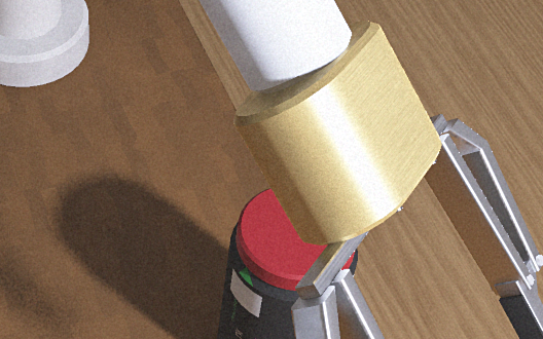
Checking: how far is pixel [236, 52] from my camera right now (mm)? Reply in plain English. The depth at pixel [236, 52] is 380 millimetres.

Measured from the camera, pixel [236, 52] is 380 millimetres away.

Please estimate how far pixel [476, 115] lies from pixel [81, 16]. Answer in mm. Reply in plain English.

As the crow flies, pixel [476, 115] to pixel [81, 16] is 868 millimetres.

